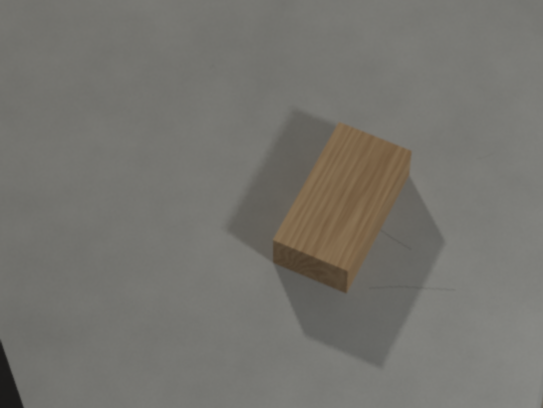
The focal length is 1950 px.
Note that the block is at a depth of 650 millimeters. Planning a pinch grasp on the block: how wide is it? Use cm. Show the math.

Depth ≈ 65.0 cm, as given
Edges: (303, 186), (380, 227)
Size in the image = √((380 − 303)² + (227 − 186)²) = 87 px
True size = depth × size in the image ÷ focal length = 65.0 × 87 ÷ 1950 = 2.9 cm
